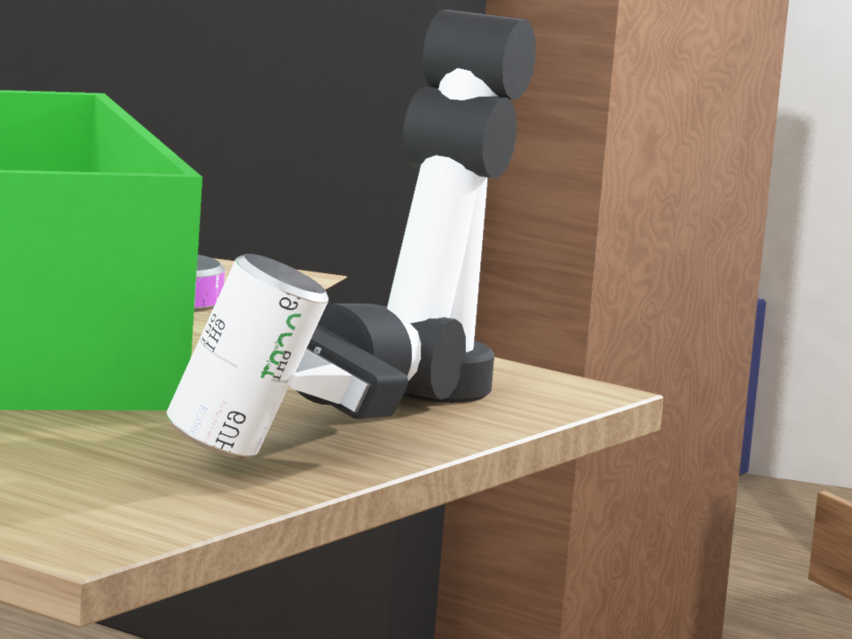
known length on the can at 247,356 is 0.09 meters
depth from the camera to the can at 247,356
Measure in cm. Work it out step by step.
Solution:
Actual span ≈ 9.0 cm (as stated)
Opposite edges: (205, 448), (288, 266)
Span in pixels = sqrt((288 - 205)^2 + (448 - 266)^2) = 200 px
Focal length ≈ 2860 px
Depth = focal length * actual span / span in pixels = 2860 * 9.0 / 200 = 128.7 cm
